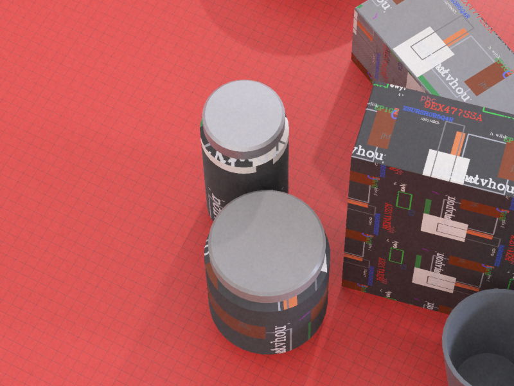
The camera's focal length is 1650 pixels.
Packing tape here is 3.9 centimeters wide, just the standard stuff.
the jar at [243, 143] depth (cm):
109.8
